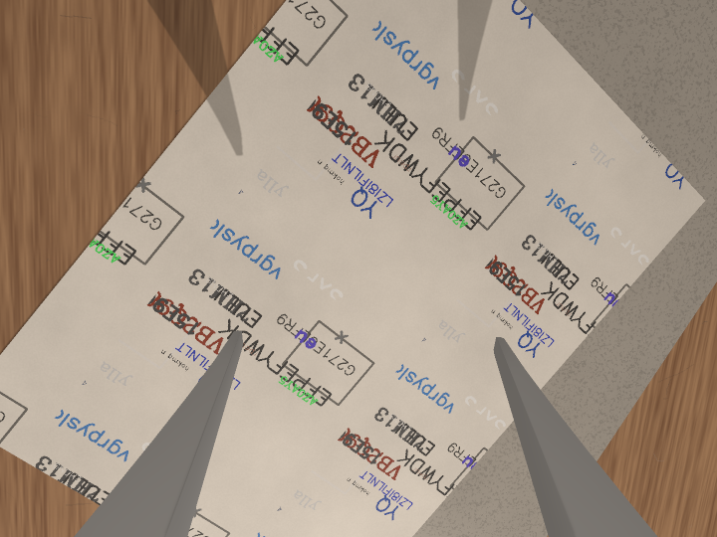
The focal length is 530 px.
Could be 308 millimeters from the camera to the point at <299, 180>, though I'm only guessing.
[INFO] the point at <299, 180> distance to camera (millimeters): 230
